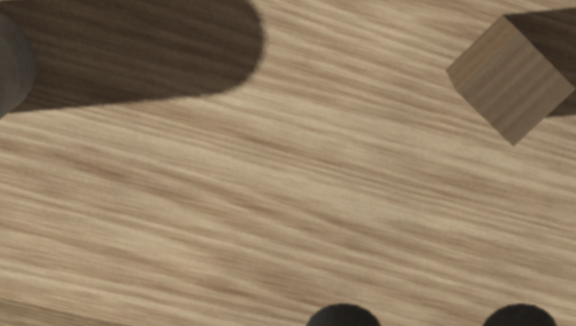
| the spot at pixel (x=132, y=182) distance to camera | 30.9 cm |
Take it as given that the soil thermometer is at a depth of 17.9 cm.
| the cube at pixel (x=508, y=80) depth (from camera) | 26 cm |
